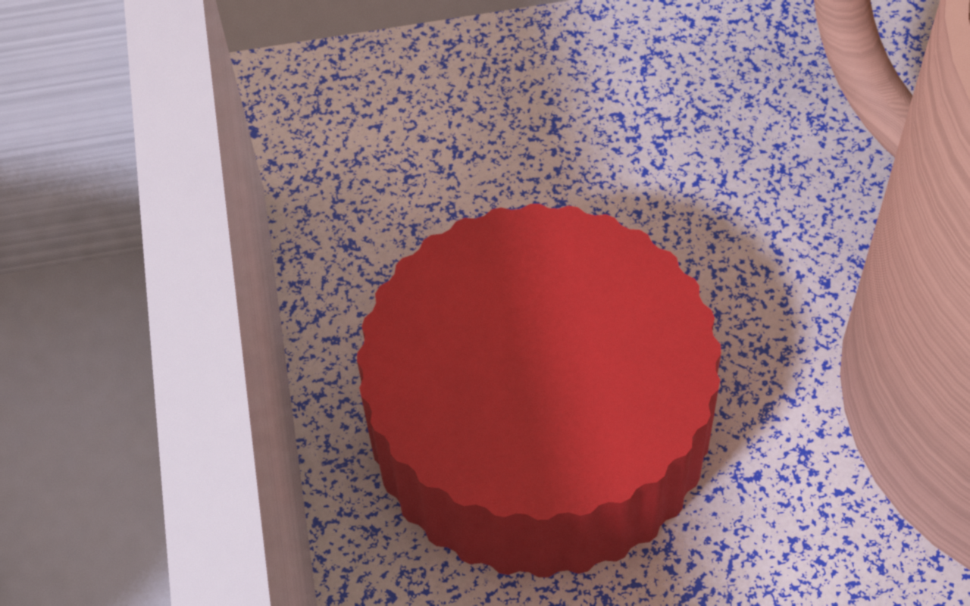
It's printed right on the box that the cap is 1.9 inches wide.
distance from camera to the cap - 8.9 inches.
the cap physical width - 1.9 inches.
